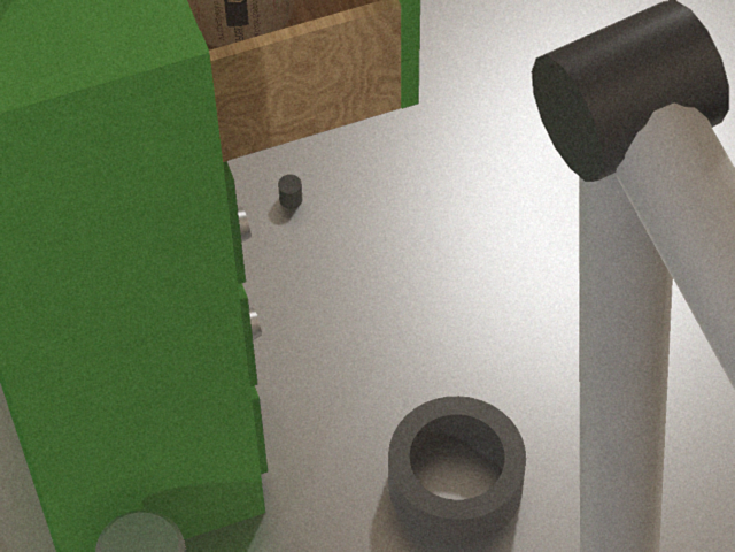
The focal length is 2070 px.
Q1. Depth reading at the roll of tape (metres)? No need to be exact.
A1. 1.7 m.

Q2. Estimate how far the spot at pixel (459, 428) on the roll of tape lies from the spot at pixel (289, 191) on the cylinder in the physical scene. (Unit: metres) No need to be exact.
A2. 0.3 m.

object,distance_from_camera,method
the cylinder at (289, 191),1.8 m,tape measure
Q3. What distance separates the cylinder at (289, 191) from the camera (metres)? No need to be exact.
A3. 1.8 m.

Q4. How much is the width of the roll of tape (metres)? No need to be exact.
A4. 0.1 m.

